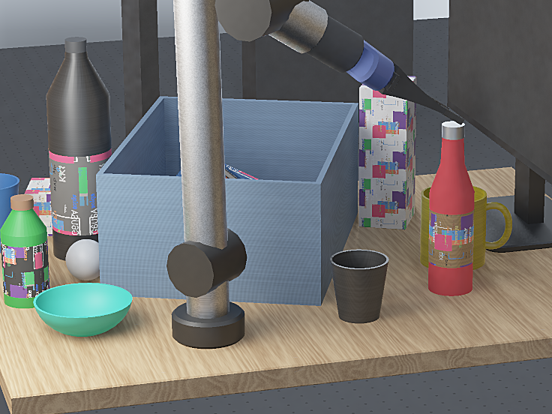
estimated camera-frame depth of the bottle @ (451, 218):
9.1 ft
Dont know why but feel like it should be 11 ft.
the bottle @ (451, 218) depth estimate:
9.1 ft
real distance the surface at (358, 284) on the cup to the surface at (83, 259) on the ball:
1.3 ft
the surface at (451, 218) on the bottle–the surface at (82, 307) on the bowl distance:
1.6 ft
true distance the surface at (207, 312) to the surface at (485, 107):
2.3 ft
